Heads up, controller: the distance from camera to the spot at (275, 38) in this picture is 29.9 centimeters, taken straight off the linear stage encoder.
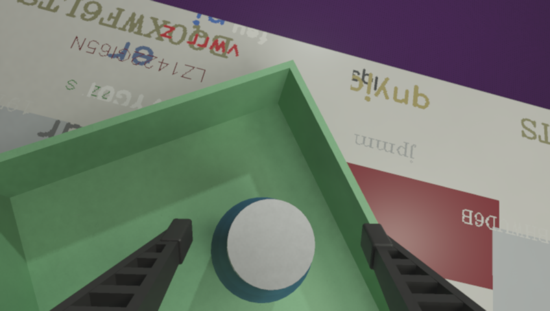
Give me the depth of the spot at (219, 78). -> It's 27.9 centimeters away.
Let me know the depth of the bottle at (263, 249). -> The depth is 13.8 centimeters.
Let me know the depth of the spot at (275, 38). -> No need to estimate: it's 29.9 centimeters.
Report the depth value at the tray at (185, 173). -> The depth is 24.8 centimeters.
